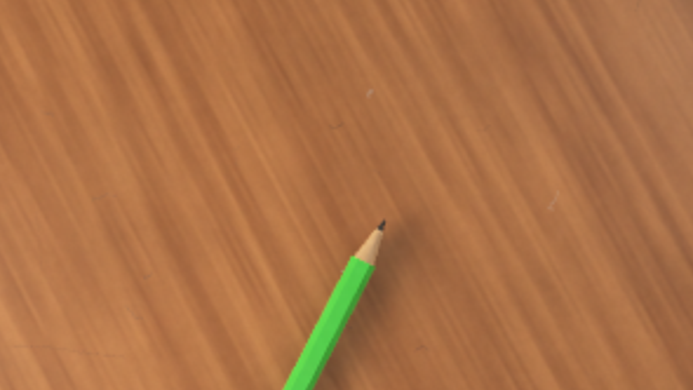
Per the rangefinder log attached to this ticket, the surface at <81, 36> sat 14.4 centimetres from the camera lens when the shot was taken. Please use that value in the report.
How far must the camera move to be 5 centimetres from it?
9.4 centimetres.

